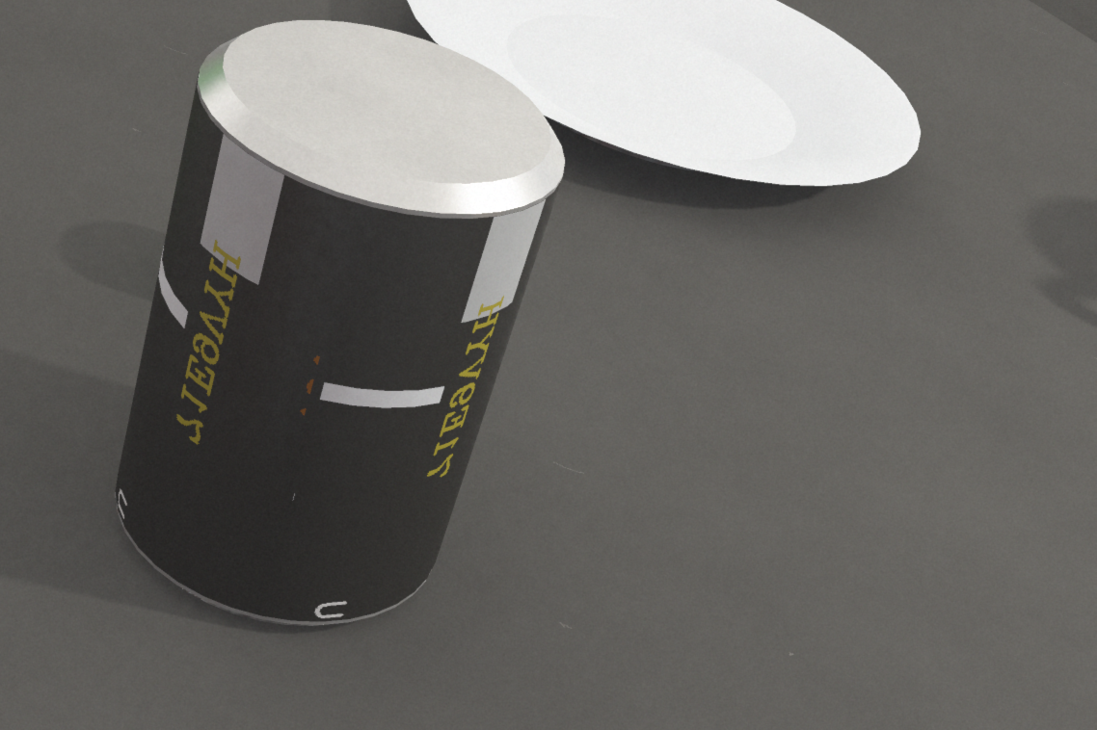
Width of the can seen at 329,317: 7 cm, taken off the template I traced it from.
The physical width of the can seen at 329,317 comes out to 7 cm.
